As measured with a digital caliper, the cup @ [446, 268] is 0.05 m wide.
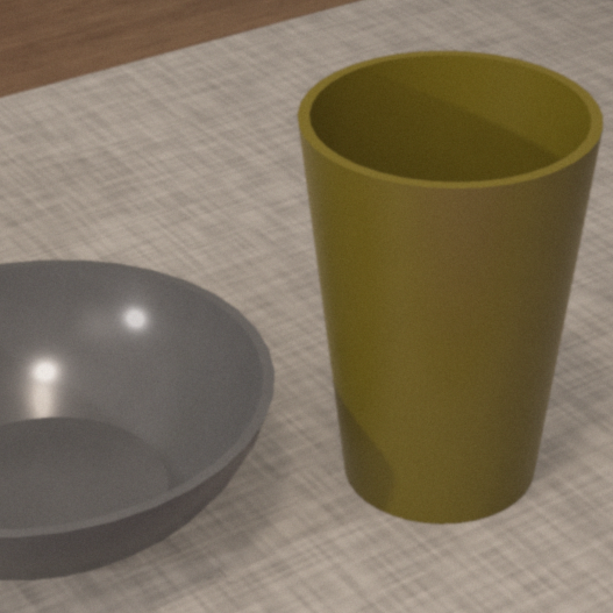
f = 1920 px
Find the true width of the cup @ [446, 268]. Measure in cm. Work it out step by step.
True span = 5.0 cm (as stated)
There's nothing to calculate: the width is 5.0 cm.
